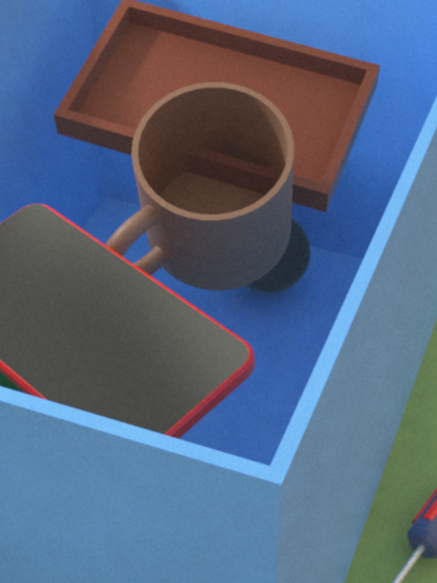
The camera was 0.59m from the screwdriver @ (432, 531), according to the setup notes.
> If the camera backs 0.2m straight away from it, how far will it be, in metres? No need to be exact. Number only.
0.79
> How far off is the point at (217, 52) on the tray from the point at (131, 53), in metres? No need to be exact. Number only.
0.05
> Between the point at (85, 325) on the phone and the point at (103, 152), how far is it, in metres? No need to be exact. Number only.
0.33
